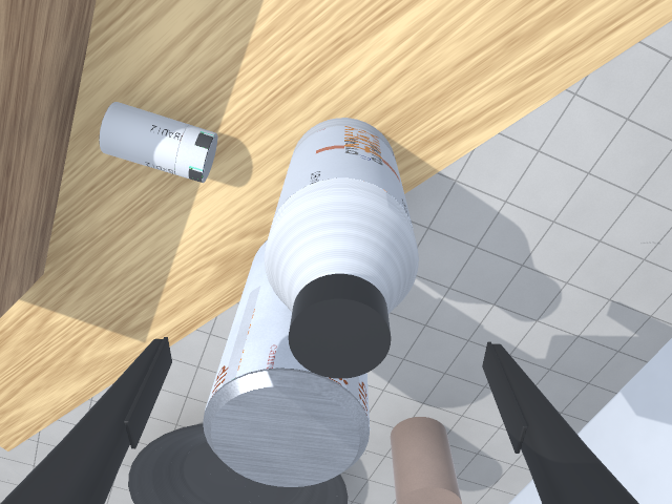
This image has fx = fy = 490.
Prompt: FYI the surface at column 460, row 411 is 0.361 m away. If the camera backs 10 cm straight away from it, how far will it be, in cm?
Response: 46.1 cm

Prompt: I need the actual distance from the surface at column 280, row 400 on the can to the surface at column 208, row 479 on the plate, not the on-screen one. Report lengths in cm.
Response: 26.4 cm

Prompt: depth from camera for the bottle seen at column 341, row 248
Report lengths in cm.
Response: 15.8 cm

